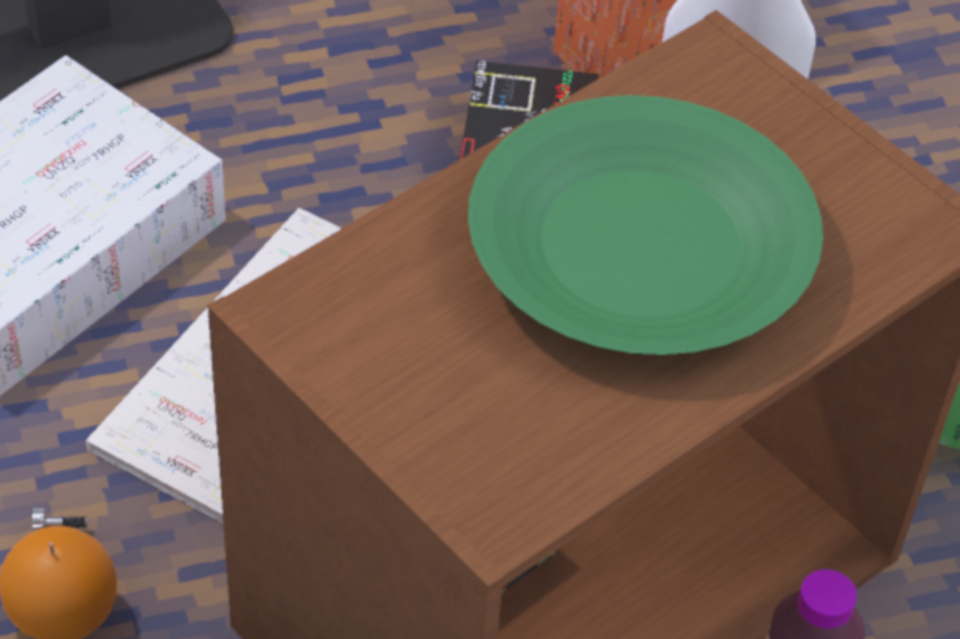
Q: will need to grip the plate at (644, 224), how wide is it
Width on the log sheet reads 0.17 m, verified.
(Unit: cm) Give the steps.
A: Real size ≈ 17.0 cm, as given
There's nothing to calculate: the width is 17.0 cm.
